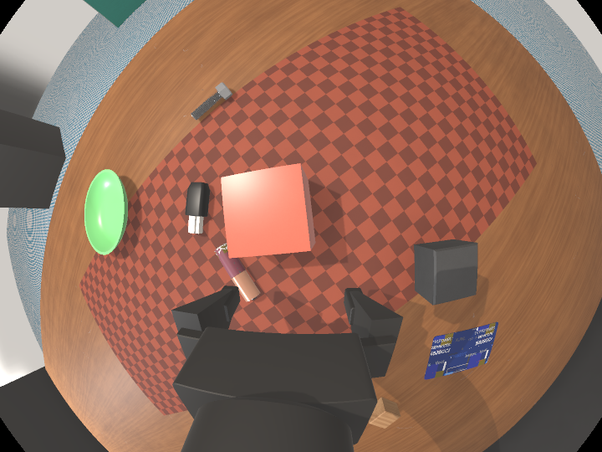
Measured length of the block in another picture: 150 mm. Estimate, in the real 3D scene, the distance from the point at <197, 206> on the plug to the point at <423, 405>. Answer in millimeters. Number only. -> 311
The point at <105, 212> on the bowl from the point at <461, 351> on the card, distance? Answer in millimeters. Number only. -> 433
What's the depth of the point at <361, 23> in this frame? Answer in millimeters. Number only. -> 164
